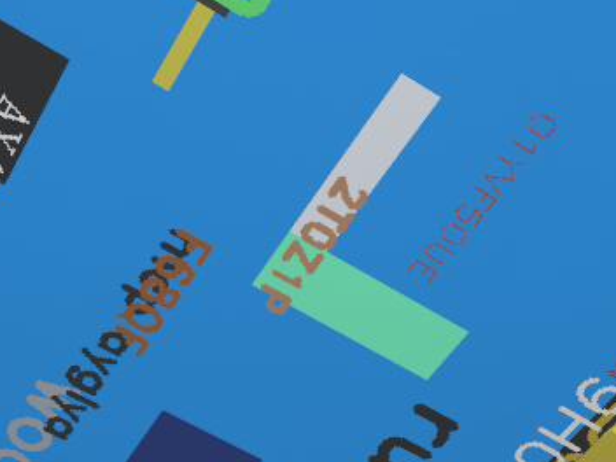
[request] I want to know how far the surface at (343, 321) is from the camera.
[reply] 0.167m
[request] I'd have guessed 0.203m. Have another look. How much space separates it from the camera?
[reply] 0.167m
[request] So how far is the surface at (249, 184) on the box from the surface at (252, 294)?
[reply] 0.022m
